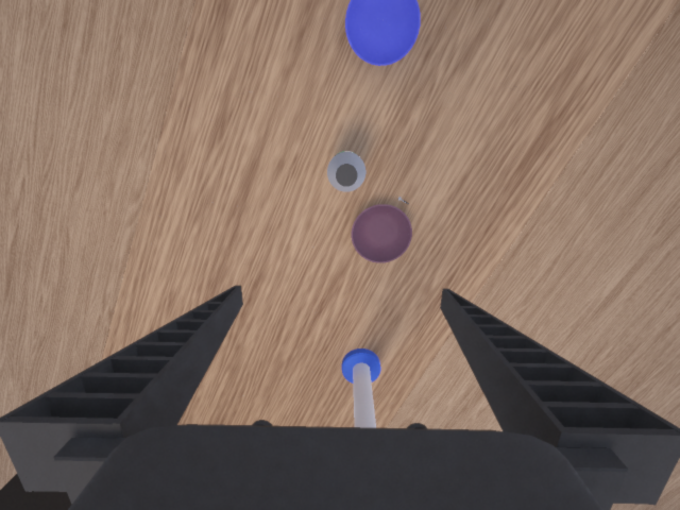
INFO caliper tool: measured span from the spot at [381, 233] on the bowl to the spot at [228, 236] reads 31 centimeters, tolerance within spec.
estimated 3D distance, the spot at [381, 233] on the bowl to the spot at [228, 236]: 31 centimeters
